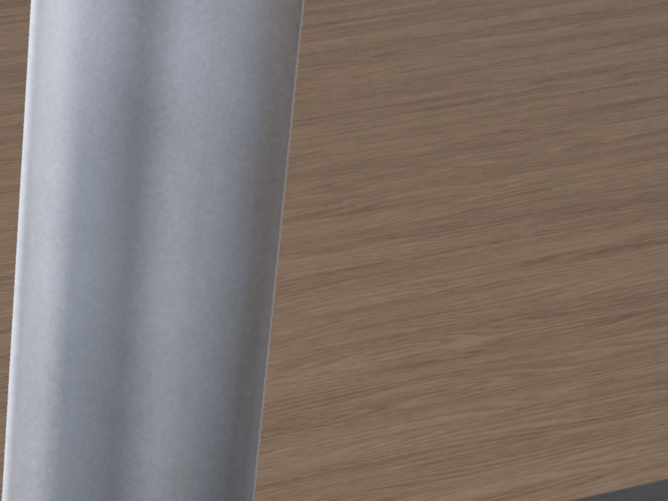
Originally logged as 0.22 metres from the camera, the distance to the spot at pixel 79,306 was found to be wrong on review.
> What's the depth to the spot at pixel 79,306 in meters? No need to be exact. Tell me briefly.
The range from the camera to the spot at pixel 79,306 is 0.36 metres.
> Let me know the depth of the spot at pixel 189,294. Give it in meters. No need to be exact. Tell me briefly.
The camera is separated from the spot at pixel 189,294 by 0.36 metres.
